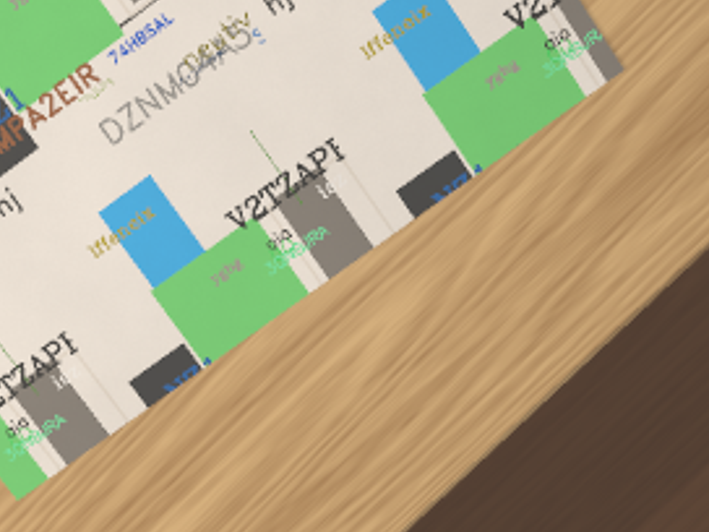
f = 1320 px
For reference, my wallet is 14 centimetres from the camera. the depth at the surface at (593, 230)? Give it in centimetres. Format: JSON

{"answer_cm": 38.3}

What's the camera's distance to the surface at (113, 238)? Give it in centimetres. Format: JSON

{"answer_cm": 36.9}

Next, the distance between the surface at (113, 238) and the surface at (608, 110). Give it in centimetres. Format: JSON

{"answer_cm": 14.2}

